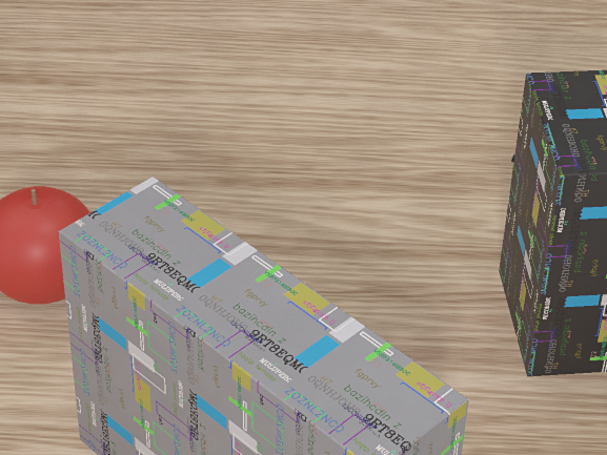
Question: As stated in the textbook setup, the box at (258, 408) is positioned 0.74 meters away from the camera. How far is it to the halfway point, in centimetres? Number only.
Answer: 37

